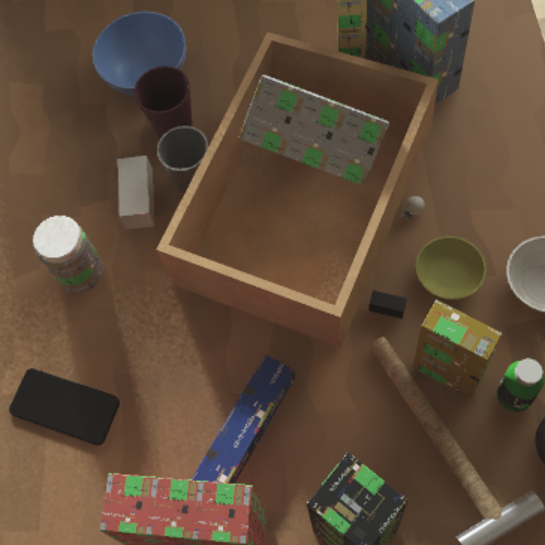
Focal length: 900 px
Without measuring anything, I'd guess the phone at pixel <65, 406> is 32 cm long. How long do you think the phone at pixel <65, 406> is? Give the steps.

Distance from the camera ≈ 124.1 cm
Edge pixels: (19, 389), (110, 422)
Apparent size = √((110 - 19)² + (422 - 389)²) = 97 px
Real size = distance from the camera · apparent size / focal length = 124.1 · 97 / 900 = 13.4 cm
